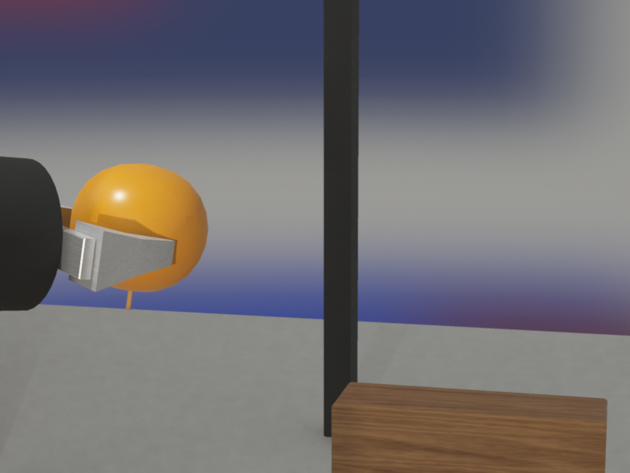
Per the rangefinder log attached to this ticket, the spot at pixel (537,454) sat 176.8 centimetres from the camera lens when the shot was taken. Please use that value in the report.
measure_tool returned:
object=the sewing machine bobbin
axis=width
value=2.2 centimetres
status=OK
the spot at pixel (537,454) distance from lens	176.8 centimetres.
